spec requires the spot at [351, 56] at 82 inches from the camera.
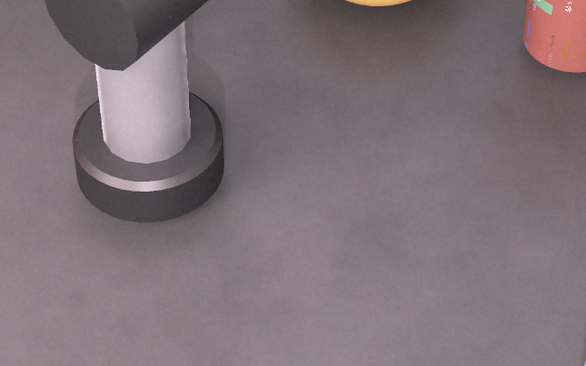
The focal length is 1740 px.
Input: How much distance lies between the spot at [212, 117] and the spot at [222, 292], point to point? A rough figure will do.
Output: Just about 4 inches.
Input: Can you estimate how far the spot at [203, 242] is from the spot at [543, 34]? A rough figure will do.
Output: They're about 10 inches apart.
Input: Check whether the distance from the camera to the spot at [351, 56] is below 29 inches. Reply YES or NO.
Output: NO
